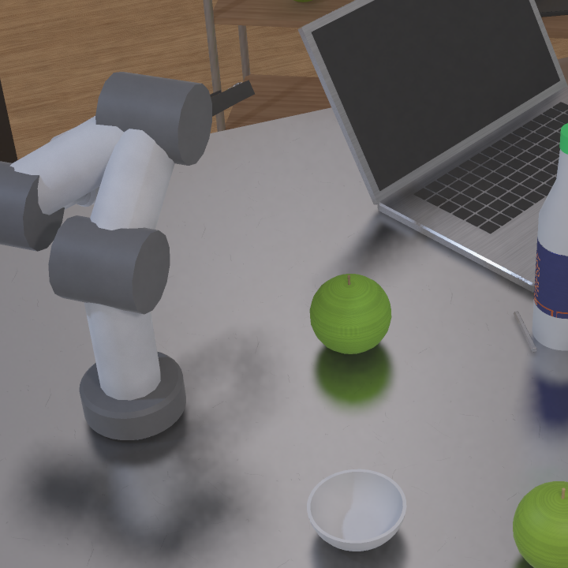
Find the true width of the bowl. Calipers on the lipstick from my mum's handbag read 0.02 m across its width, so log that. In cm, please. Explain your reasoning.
Depth ~ 117.4 cm
Opposite edges: (307, 510), (405, 510)
Apparent size = 405 - 307 = 98 px
Focal length ~ 1400 px
True size = depth * apparent size / focal length = 117.4 * 98 / 1400 = 8.2 cm
